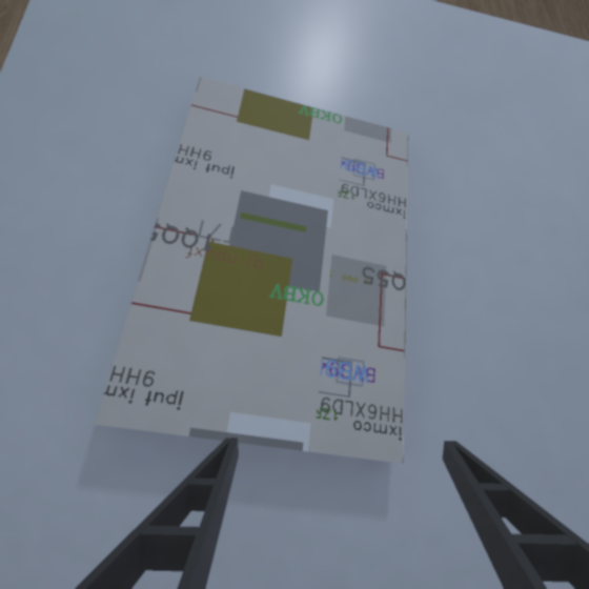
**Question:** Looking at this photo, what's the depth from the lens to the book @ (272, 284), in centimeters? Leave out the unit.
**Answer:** 21.8

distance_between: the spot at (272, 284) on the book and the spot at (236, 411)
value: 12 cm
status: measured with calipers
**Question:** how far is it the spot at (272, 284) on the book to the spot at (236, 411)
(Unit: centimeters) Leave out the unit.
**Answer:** 12

